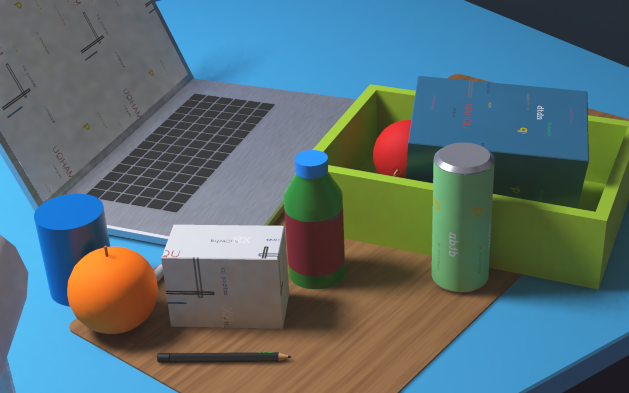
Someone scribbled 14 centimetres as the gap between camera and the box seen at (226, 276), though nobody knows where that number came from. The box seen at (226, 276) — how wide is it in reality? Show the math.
Depth ≈ 92.7 cm
Endpoints: (163, 276), (287, 277)
Apparent span = √((287 − 163)² + (277 − 276)²) = 124 px
Focal length ≈ 1050 px
Actual span = depth × apparent span ÷ focal length = 92.7 × 124 ÷ 1050 = 10.9 cm
